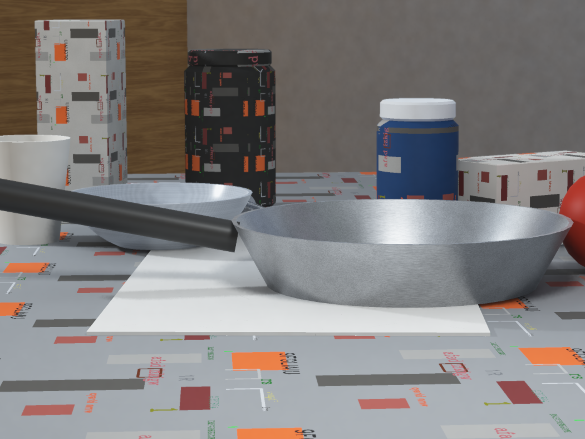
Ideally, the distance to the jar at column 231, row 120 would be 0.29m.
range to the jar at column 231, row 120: 1.49m
